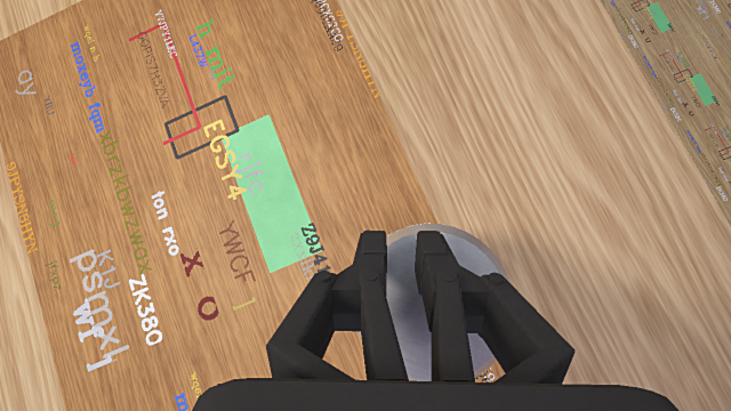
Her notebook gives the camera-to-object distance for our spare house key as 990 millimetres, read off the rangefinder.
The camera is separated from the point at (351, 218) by 265 millimetres.
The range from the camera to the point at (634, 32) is 1023 millimetres.
